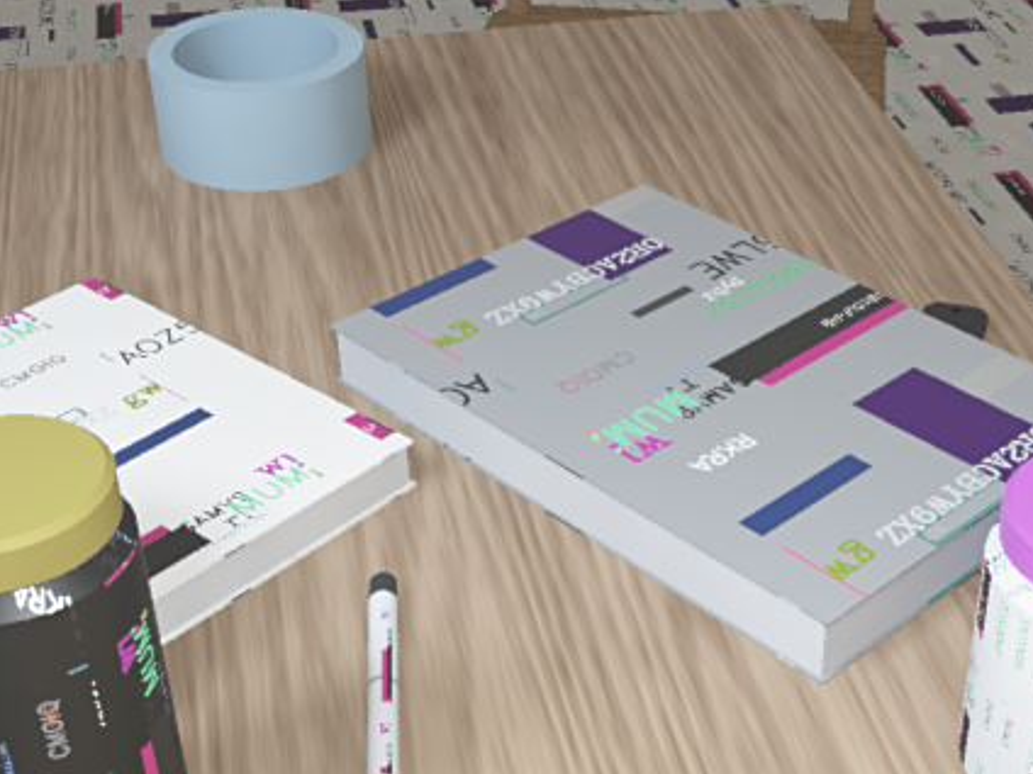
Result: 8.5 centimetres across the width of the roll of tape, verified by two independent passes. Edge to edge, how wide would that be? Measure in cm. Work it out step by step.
Actual size ≈ 8.5 cm (as stated)
No estimate is needed, so the answer is 8.5 cm.
